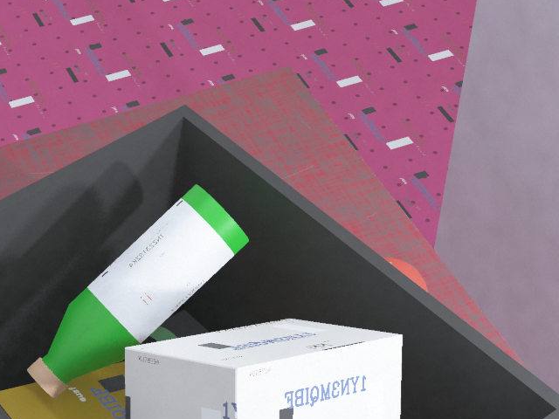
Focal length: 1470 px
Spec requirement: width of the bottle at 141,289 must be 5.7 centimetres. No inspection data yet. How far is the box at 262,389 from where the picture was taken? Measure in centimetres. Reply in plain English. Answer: Somewhere near 87.8 centimetres.
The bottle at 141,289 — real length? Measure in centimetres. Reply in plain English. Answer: It comes to about 18.1 centimetres.
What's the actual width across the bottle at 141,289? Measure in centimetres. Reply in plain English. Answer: Approximately 5.5 centimetres.
